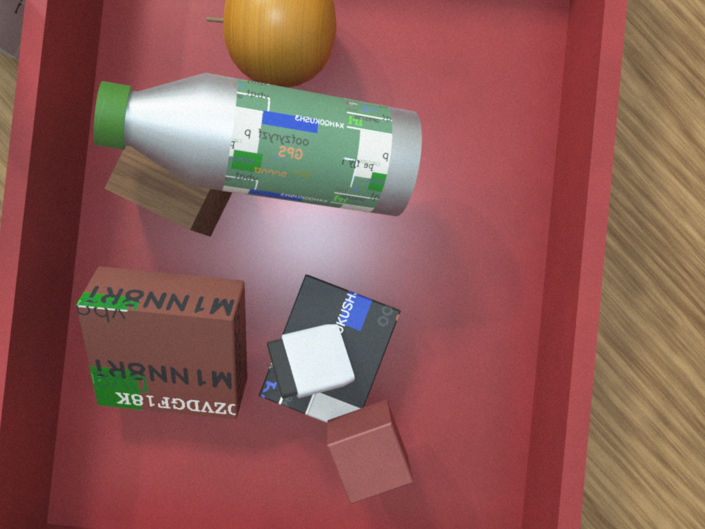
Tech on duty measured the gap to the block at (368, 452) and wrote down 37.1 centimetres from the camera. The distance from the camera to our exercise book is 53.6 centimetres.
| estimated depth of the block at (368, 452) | 37.1 centimetres |
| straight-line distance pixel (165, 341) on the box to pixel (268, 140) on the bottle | 11.9 centimetres |
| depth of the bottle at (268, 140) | 33.9 centimetres |
